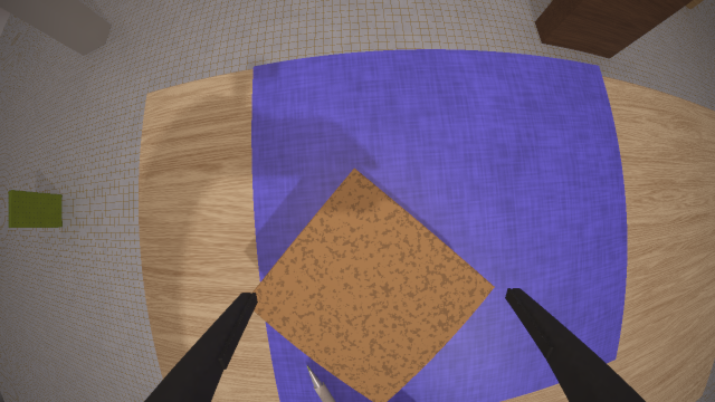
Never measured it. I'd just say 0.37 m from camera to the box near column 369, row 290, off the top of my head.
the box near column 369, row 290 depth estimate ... 0.2 m
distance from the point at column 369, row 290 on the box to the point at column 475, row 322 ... 0.13 m
